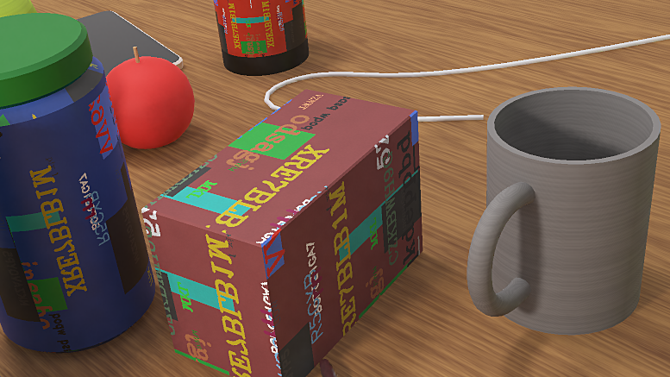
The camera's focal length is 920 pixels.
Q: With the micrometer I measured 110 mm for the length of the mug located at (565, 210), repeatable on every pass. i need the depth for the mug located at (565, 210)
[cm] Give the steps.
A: Physical size ≈ 11.0 cm (from the question)
Opposite edges: (546, 332), (577, 87)
Size in pixels = √((577 - 546)² + (332 - 87)²) = 247 px
Depth = focal length · physical size / size in pixels = 920 · 11.0 / 247 = 41.0 cm
